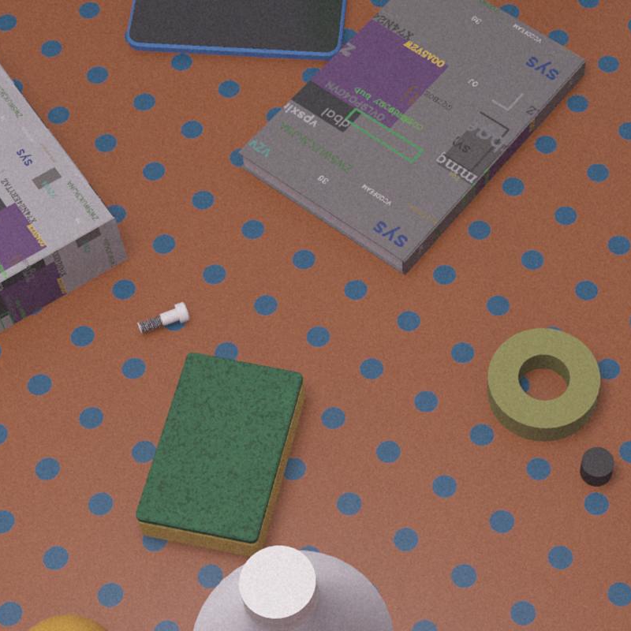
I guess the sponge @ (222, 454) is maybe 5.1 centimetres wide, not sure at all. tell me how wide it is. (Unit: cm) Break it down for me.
Distance ≈ 100.2 cm
Edge pixels: (160, 436), (284, 471)
Span in pixels = √((284 − 160)² + (471 − 436)²) = 129 px
Focal length ≈ 1690 px
True span = distance × span in pixels ÷ focal length = 100.2 × 129 ÷ 1690 = 7.6 cm
